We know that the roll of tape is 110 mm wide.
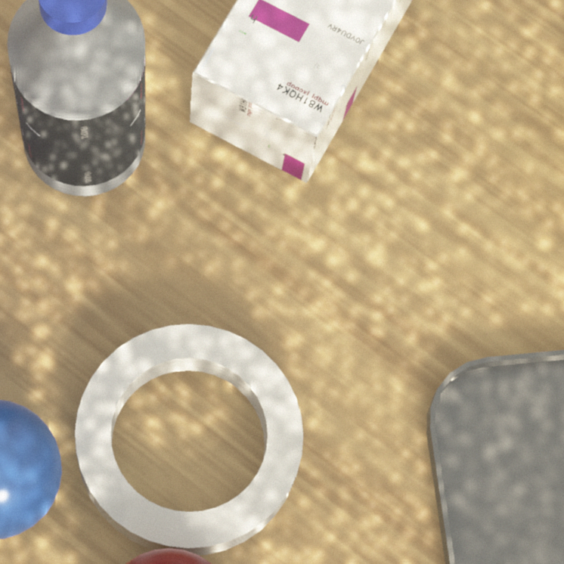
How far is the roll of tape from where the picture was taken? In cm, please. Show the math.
Real size: about 11.0 cm (from the question)
Endpoints: (75, 427), (302, 450)
Size in pixels = sqrt((302 - 75)^2 + (450 - 427)^2) = 228 px
Focal length: about 1900 px
Depth = focal length * real size / size in pixels = 1900 * 11.0 / 228 = 91.7 cm
